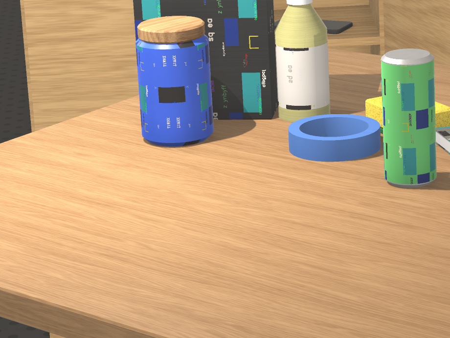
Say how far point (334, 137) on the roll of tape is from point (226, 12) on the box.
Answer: 23 centimeters
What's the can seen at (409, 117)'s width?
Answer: 5 centimeters
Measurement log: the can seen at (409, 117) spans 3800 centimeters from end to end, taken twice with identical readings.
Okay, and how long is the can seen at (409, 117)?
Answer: I think there's been a mix-up: it looks like 14 centimeters, not 3800 centimeters.
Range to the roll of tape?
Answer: 183 centimeters
